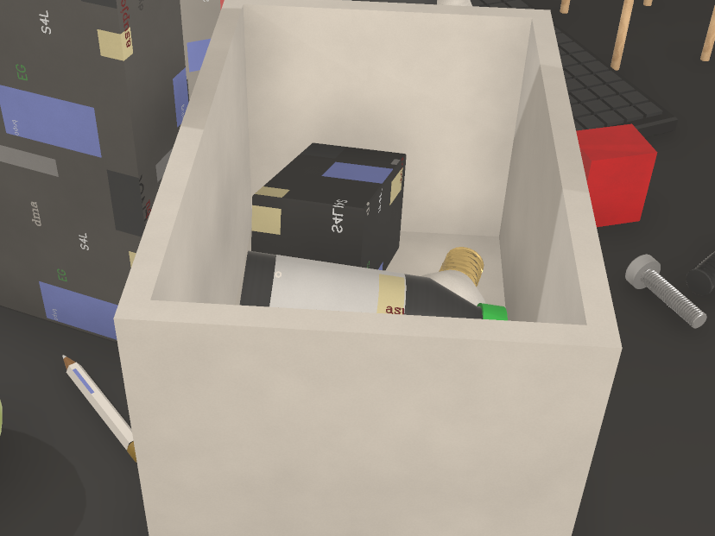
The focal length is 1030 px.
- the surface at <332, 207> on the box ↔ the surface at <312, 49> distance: 5.2 inches
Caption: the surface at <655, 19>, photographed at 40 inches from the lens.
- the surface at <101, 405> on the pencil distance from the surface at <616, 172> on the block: 15.1 inches
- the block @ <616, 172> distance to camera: 28.3 inches
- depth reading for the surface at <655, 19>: 40 inches
